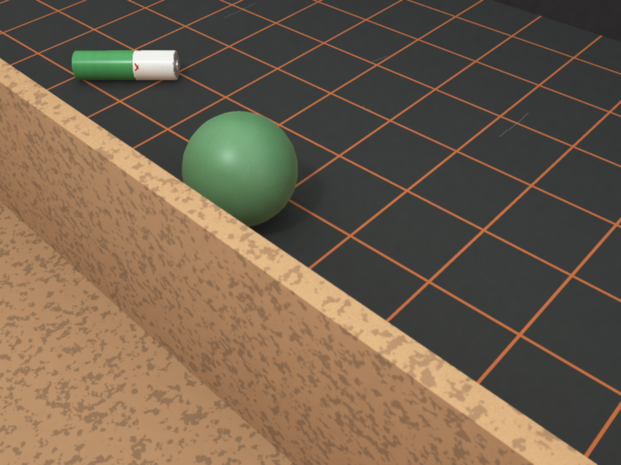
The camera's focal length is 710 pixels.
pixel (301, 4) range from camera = 414 millimetres.
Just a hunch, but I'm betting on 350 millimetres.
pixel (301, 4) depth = 414 millimetres.
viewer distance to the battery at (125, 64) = 342 millimetres.
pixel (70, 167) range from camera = 201 millimetres.
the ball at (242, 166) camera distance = 241 millimetres.
